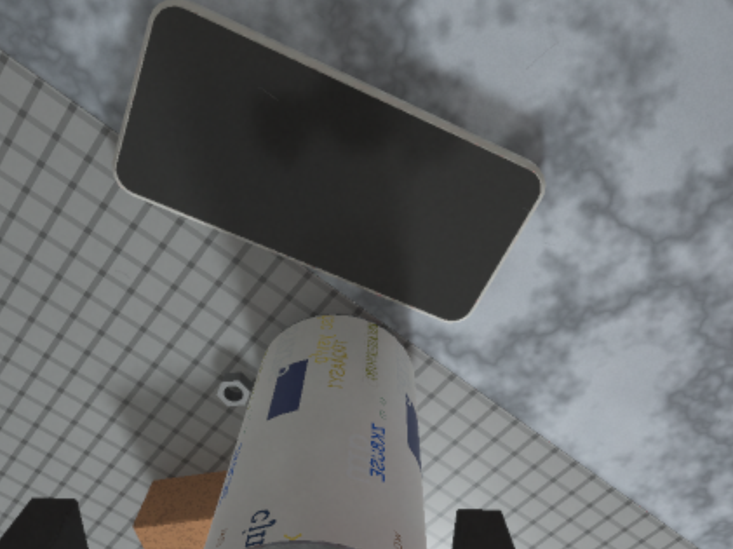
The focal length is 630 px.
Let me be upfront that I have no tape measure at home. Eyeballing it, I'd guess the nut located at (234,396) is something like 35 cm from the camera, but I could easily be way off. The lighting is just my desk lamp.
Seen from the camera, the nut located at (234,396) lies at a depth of 27 cm.
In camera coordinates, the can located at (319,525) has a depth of 16 cm.
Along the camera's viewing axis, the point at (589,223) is 24 cm out.
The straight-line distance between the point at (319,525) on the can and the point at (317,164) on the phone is 12 cm.
